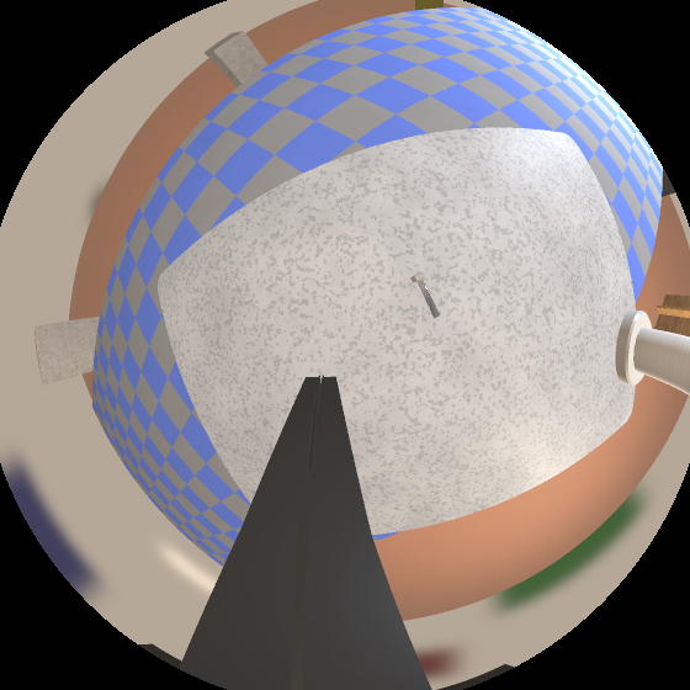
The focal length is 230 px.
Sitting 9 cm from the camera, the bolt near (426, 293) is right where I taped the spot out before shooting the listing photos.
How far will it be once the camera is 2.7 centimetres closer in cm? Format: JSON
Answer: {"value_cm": 6.3}
